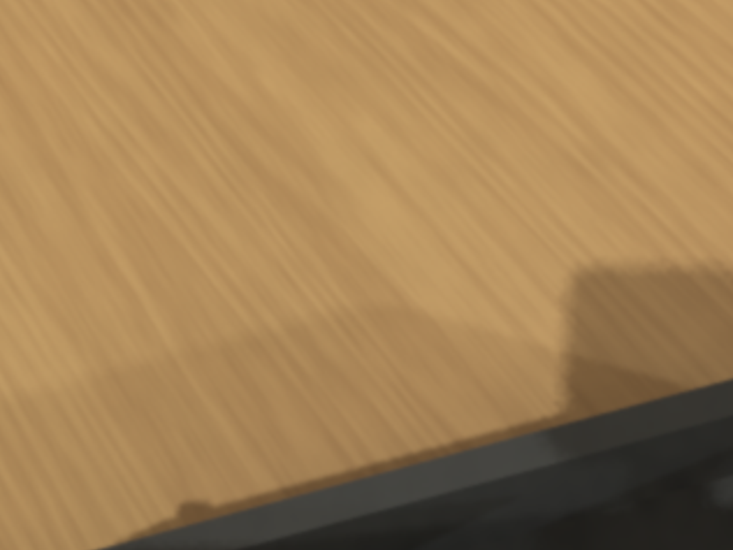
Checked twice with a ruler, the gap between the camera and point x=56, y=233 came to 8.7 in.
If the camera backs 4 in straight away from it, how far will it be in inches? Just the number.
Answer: 12.7
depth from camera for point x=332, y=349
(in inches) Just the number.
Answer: 7.7
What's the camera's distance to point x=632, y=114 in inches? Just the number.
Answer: 8.2
